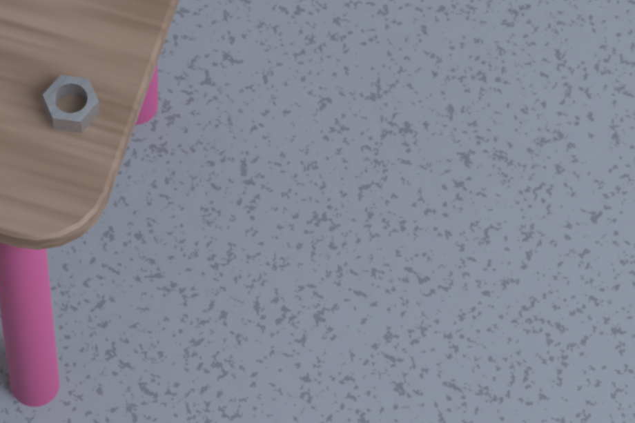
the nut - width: 1.5 cm
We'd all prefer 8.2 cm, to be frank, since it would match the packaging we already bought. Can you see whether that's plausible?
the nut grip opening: 1.5 cm
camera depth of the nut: 71.3 cm
